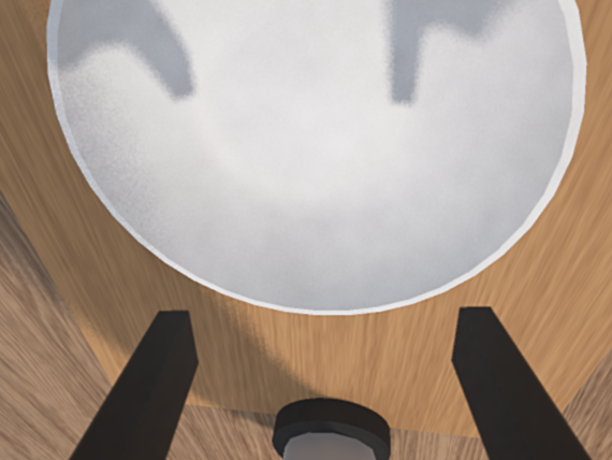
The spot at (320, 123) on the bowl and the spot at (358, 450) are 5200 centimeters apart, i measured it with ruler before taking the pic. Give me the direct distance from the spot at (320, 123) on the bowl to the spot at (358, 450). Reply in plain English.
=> It looks closer to 23.6 centimeters, so I'd double-check that 5200 centimeters.
